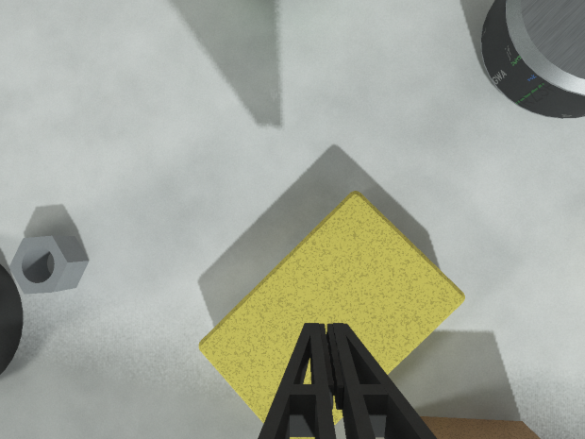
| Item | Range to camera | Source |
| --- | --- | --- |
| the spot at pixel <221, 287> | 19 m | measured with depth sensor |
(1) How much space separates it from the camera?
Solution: About 19.2 cm, going by the photo. Is 19 m a typo?
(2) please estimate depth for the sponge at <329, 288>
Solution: 15.8 cm
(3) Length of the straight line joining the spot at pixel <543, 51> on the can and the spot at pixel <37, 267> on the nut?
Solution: 29.1 cm
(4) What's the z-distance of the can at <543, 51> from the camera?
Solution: 14.5 cm
